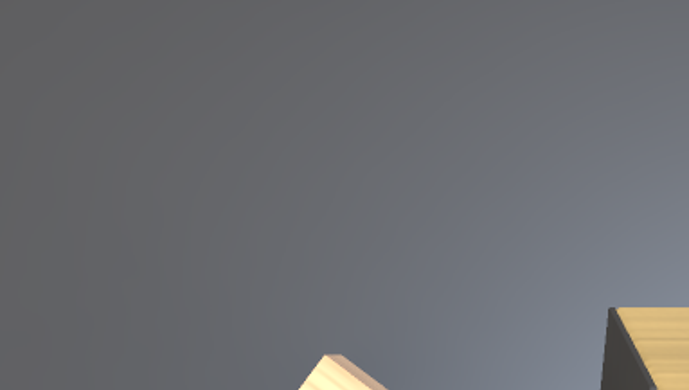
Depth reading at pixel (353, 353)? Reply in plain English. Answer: About 6.6 inches.
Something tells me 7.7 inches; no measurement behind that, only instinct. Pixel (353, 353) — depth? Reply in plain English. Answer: It's 6.6 inches away.
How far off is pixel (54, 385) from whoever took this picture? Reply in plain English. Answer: Looks like 6.7 inches.
